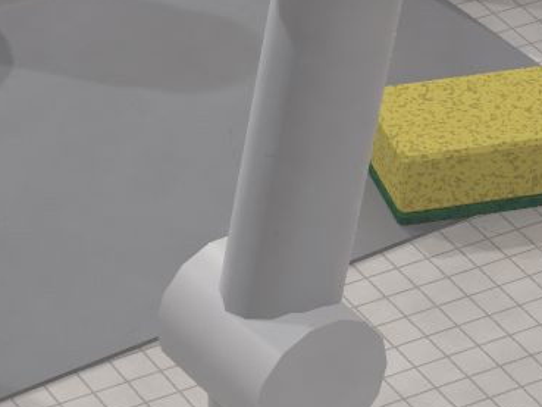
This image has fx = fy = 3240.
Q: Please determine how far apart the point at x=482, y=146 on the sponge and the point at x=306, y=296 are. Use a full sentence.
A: Measured in 3D, the distance from the point at x=482, y=146 on the sponge to the point at x=306, y=296 is 29.5 centimetres.
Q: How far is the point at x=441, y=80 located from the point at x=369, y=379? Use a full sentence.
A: Measured point to point, the point at x=441, y=80 and the point at x=369, y=379 are 32 centimetres apart.
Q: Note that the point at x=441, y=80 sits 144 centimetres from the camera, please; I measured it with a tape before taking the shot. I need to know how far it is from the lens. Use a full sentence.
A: Along the camera's viewing axis, the point at x=441, y=80 is 144 centimetres out.
